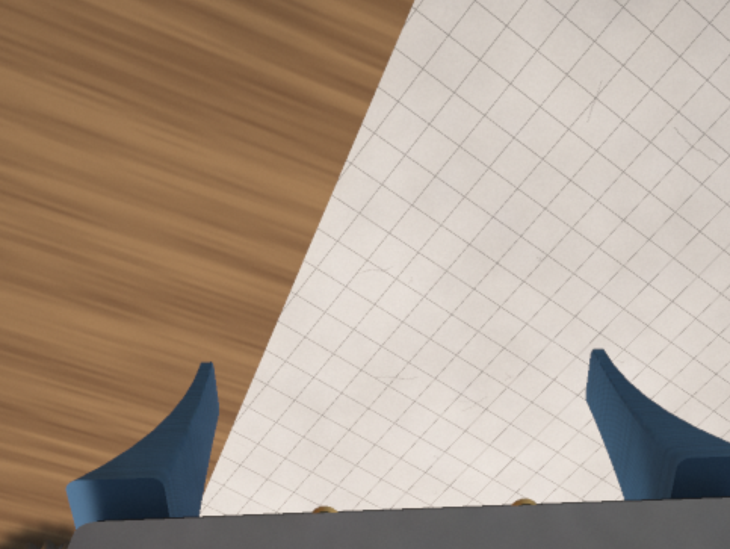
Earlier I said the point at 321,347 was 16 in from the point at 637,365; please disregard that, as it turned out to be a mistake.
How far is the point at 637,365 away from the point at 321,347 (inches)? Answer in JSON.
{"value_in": 4.6}
